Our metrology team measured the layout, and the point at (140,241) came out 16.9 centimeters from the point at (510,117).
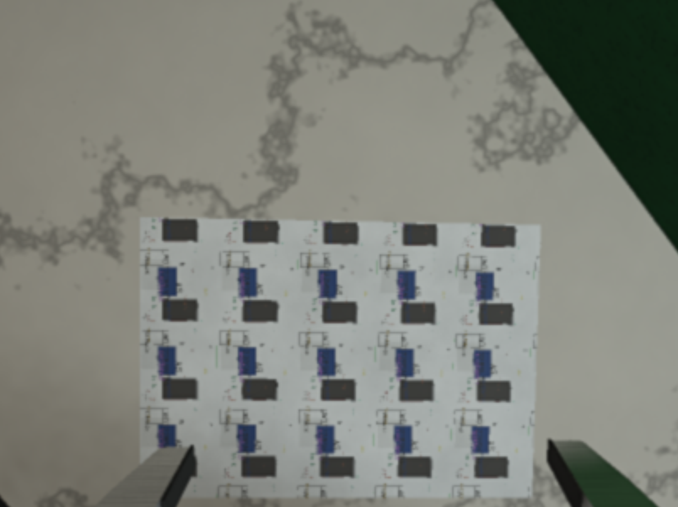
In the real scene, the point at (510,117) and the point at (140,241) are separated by 16.9 centimeters, point to point.
